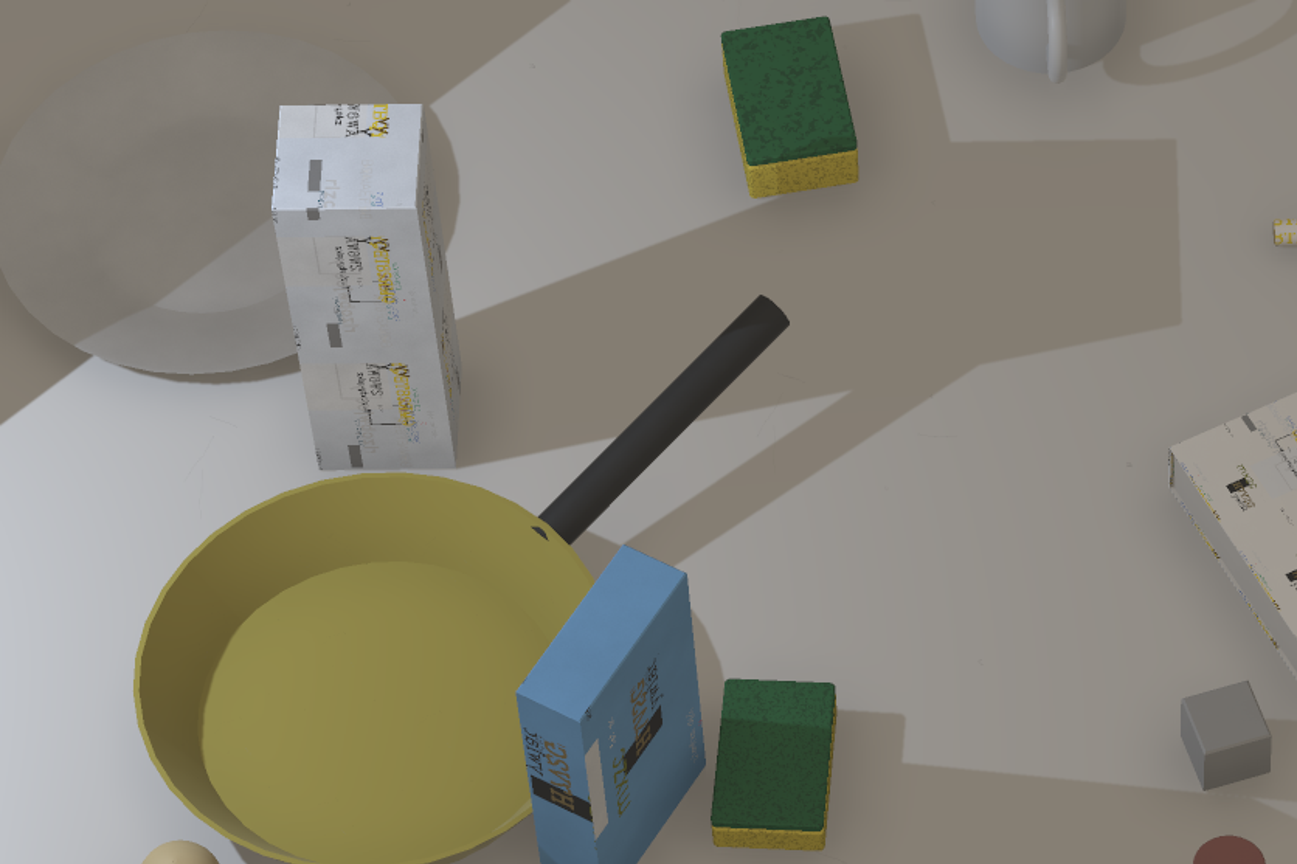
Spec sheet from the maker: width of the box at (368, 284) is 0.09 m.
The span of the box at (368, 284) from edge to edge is 0.09 m.
